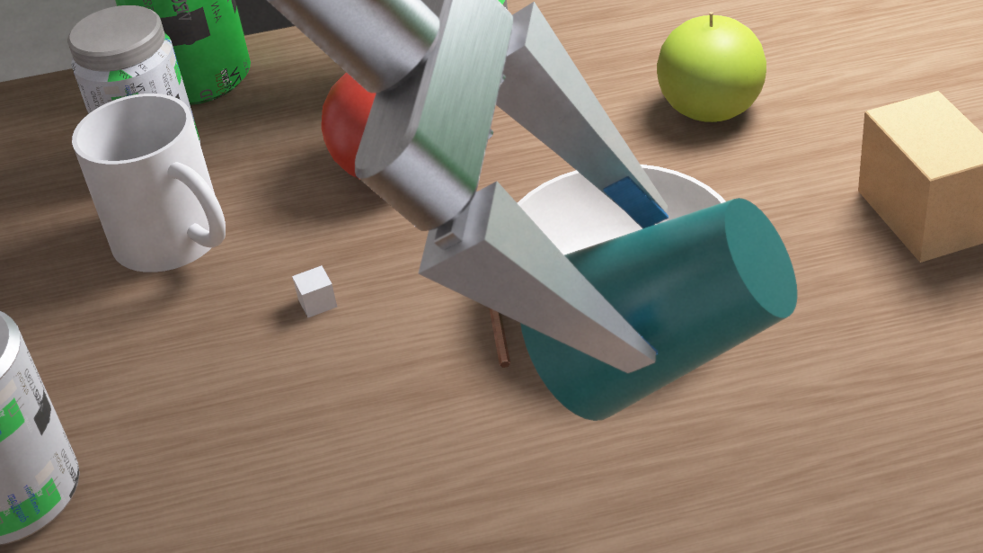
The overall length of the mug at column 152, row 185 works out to 4.5 inches.
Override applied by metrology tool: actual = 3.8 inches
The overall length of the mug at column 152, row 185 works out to 3.8 inches.
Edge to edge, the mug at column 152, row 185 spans 2.4 inches.
